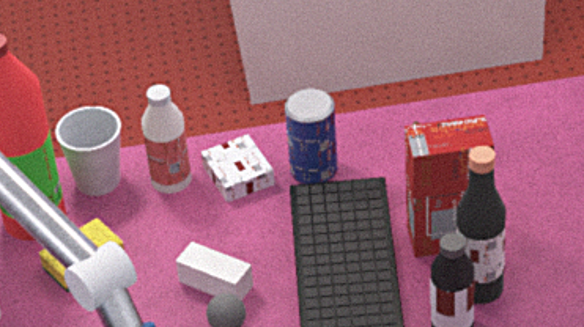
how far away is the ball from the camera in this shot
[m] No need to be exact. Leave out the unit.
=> 2.4
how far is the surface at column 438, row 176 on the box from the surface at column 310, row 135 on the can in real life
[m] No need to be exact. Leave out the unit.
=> 0.2
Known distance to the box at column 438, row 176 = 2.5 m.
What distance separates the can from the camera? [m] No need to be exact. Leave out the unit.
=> 2.7
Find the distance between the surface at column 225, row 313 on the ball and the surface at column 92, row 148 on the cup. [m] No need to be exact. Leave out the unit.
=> 0.3
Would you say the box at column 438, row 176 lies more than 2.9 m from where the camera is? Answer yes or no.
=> no
